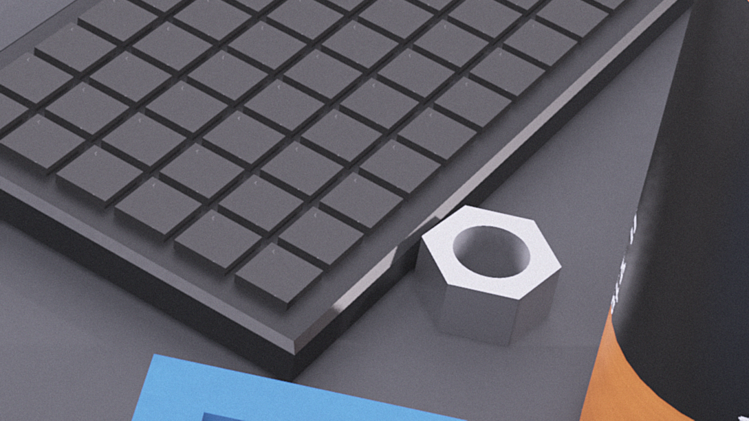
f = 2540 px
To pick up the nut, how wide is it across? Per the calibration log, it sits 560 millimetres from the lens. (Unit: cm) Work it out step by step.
Depth ≈ 56.0 cm (as stated)
Endpoints: (417, 260), (554, 291)
Apparent span = √((554 - 417)² + (291 - 260)²) = 140 px
Physical span = depth · apparent span / focal length = 56.0 · 140 / 2540 = 3.1 cm
